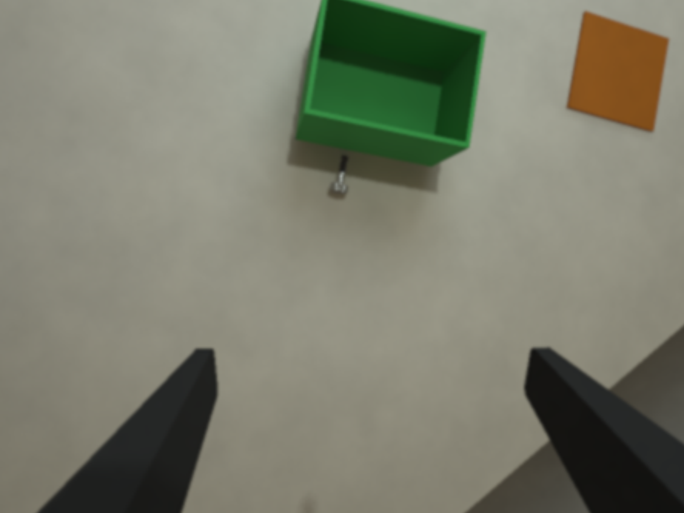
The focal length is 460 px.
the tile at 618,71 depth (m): 0.41
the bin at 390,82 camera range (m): 0.37
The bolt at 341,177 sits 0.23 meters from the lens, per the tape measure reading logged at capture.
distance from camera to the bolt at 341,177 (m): 0.23
